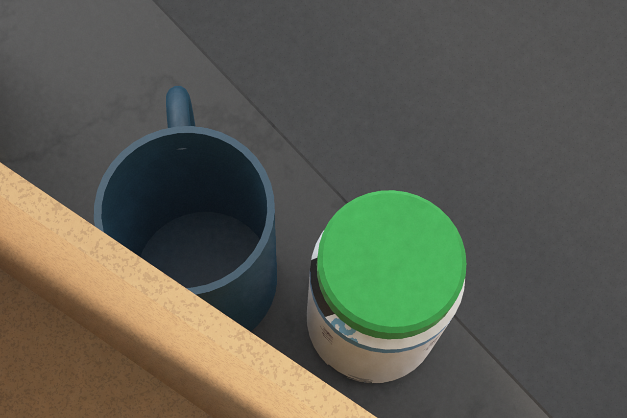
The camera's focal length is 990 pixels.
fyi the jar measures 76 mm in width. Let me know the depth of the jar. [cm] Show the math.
True span ≈ 7.6 cm (as stated)
Edges: (309, 279), (462, 294)
Span in the image = sqrt((462 - 309)^2 + (294 - 279)^2) = 154 px
Depth = focal length * true span / span in the image = 990 * 7.6 / 154 = 48.9 cm
